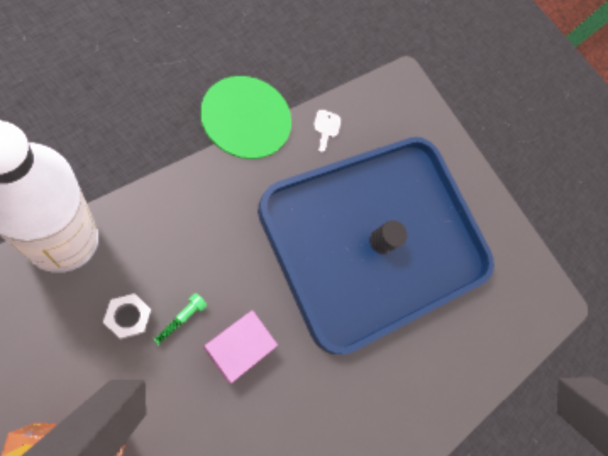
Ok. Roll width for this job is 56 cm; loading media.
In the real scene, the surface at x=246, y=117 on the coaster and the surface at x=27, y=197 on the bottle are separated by 25.4 cm, point to point.
